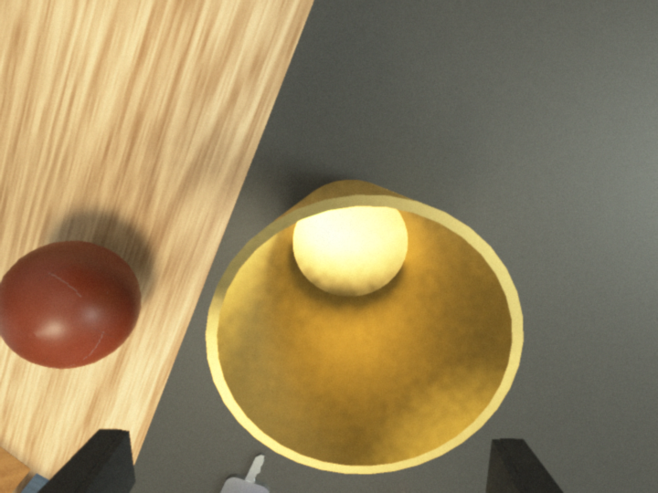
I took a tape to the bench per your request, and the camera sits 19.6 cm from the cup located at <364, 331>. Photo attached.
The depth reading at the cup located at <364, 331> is 19.6 cm.
